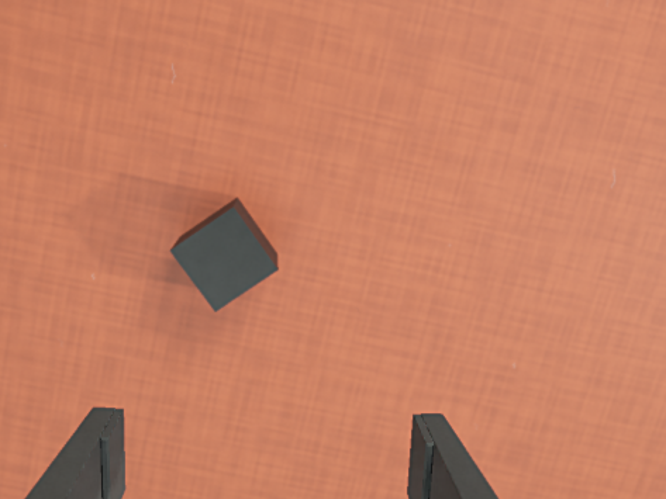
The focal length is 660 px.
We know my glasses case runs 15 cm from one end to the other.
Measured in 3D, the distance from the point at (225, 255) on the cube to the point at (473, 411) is 14 cm.
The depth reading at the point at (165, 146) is 26 cm.
